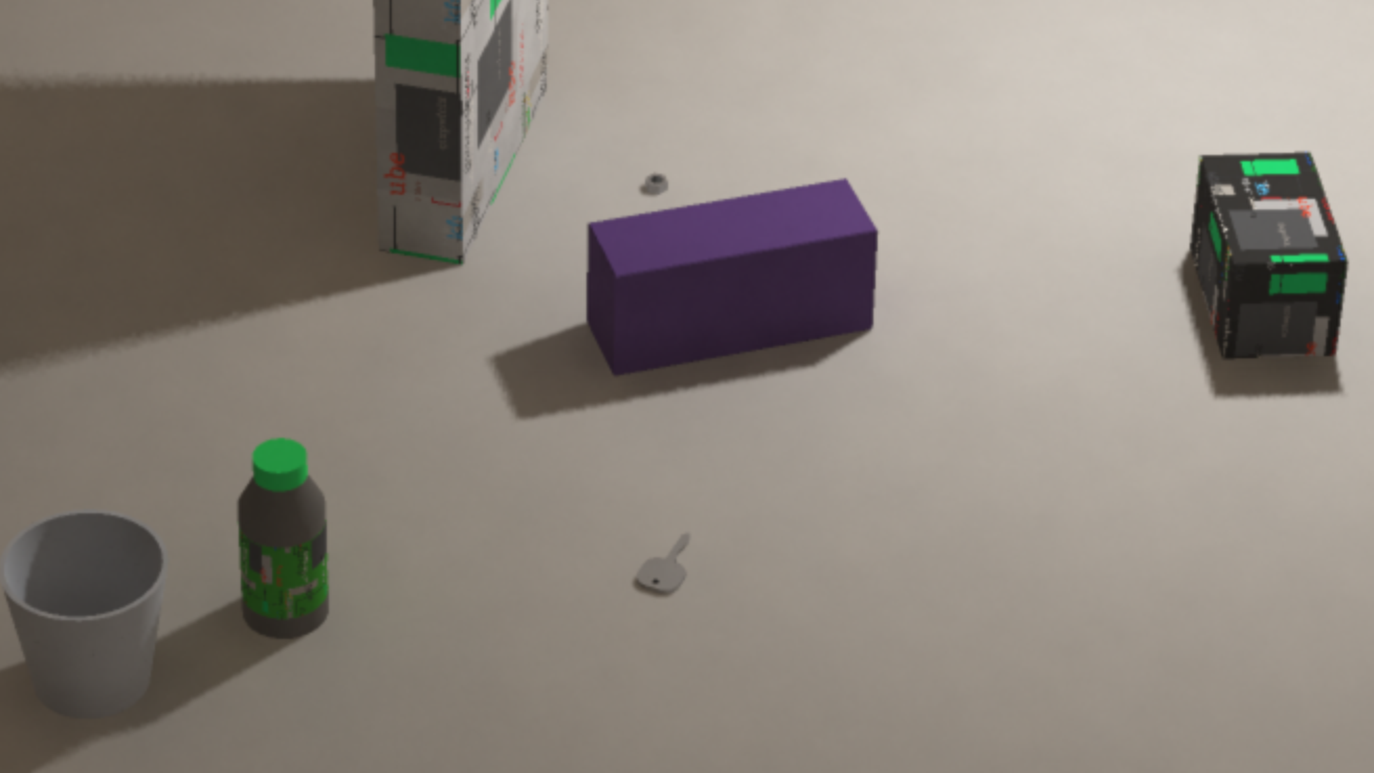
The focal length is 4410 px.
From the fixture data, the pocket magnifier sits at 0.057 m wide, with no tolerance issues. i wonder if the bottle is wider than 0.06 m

Nope.

